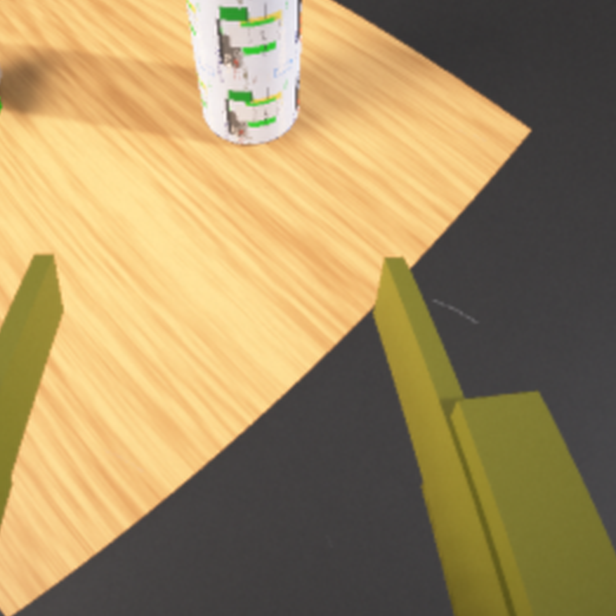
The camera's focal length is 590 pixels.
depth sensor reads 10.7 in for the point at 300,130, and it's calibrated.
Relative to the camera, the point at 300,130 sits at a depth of 10.7 in.
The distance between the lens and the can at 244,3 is 7.3 in.
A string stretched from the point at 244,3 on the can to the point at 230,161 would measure 3.5 in.
